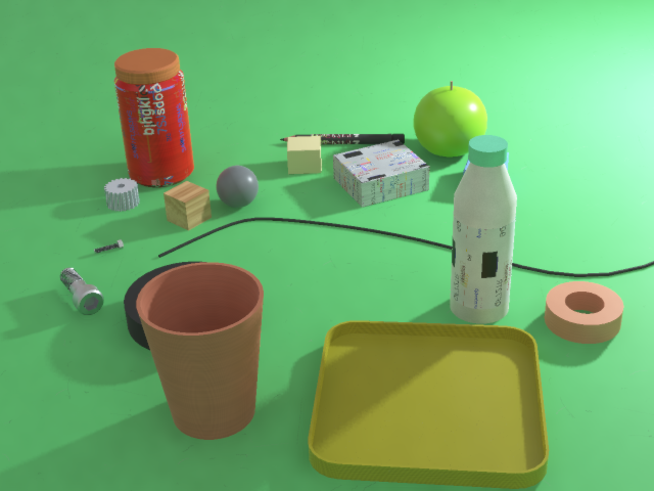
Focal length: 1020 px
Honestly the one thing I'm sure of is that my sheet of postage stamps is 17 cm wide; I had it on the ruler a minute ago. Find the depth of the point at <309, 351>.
Its depth is about 83.6 cm.
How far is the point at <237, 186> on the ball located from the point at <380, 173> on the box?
I'd say 14.4 cm.
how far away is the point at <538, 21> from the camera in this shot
Approximately 145.8 cm.
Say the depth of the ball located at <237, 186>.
I'd say 101.2 cm.
